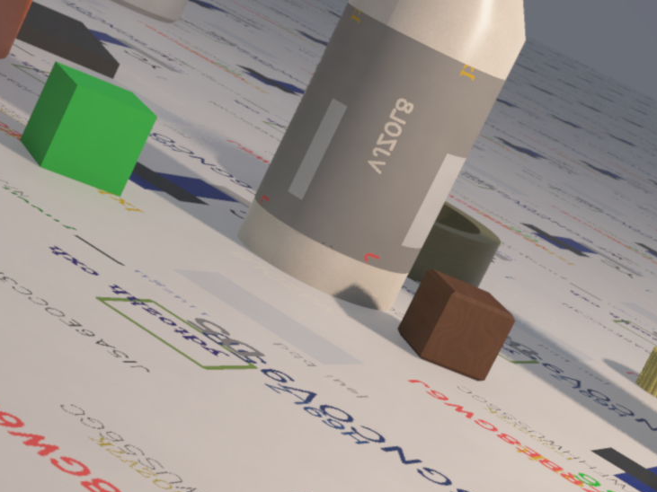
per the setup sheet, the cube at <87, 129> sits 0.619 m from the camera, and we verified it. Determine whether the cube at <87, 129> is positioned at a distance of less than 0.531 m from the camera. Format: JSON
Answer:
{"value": false}
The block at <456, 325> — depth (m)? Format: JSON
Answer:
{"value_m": 0.608}
